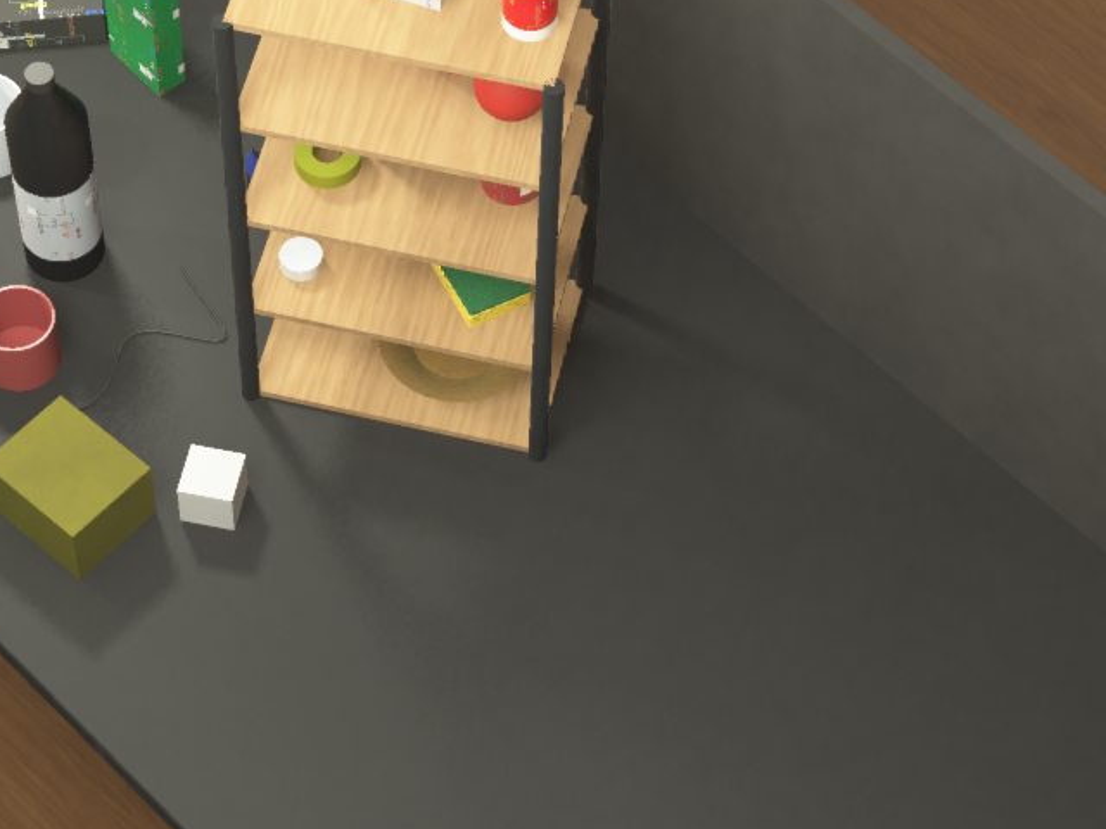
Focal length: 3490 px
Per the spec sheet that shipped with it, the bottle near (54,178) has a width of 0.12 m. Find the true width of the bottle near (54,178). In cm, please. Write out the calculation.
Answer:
Physical span ≈ 12.0 cm (from the question)
Answer: 12.0 cm
